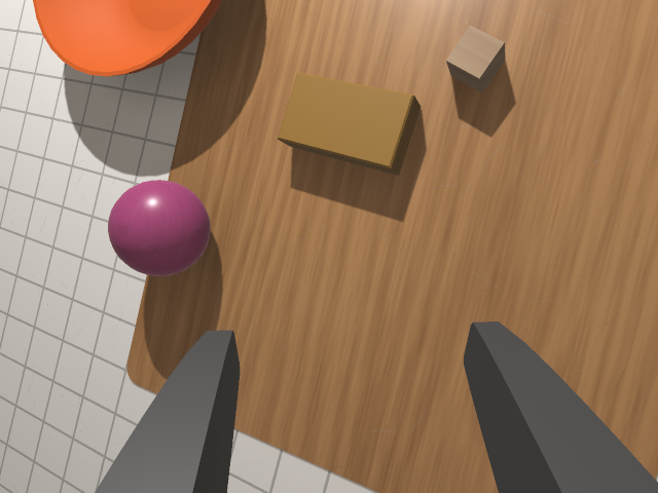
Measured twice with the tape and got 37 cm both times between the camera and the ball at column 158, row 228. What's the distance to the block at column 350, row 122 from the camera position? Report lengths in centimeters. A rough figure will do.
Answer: 36
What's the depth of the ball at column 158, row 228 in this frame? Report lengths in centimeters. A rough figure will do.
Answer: 37
